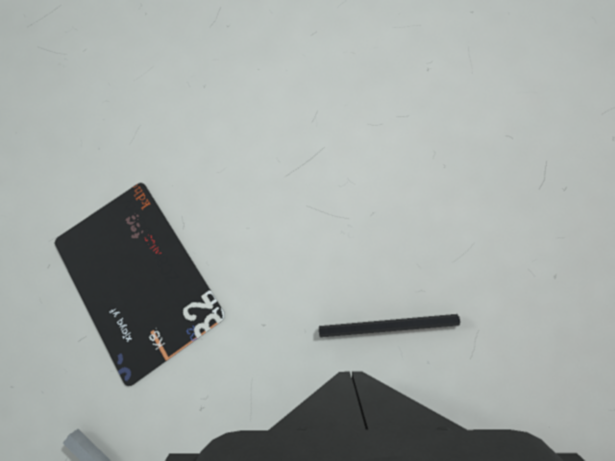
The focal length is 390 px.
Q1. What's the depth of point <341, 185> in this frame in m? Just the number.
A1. 0.191

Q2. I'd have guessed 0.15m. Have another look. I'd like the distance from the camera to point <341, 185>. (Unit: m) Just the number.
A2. 0.191

